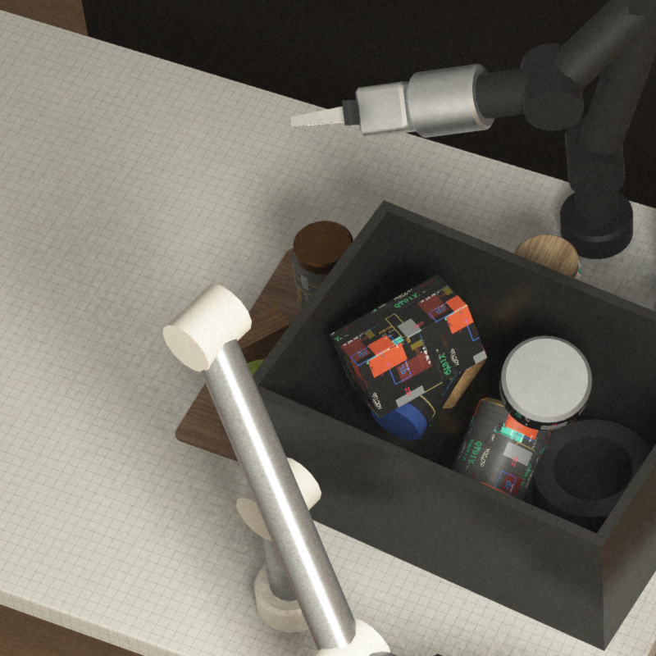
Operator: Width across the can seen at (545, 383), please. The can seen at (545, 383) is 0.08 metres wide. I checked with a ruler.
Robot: 0.08 metres
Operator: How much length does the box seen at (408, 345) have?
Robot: 0.13 metres
